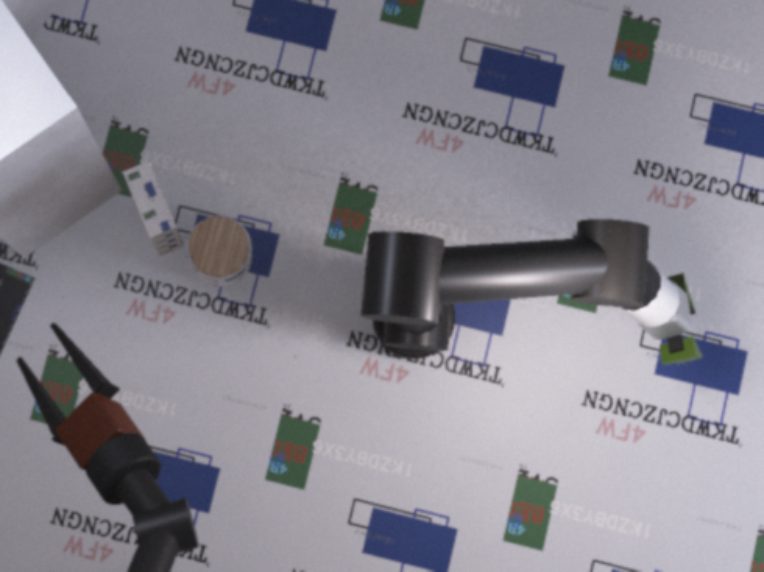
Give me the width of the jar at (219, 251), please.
0.08 metres
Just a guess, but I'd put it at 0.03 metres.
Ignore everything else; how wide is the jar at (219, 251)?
0.08 metres
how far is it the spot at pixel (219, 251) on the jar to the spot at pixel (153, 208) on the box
0.12 metres
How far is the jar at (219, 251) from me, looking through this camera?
2.22 metres
